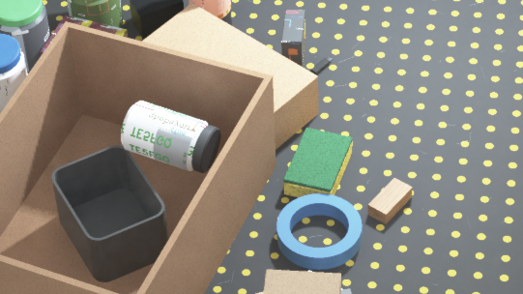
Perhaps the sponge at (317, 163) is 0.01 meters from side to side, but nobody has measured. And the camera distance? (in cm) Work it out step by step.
True size ≈ 7.0 cm
Edge pixels: (294, 155), (341, 175)
Apparent size = √((341 - 294)² + (175 - 155)²) = 51 px
Focal length ≈ 1640 px
Depth = focal length × true size / apparent size = 1640 × 7.0 / 51 = 225.1 cm
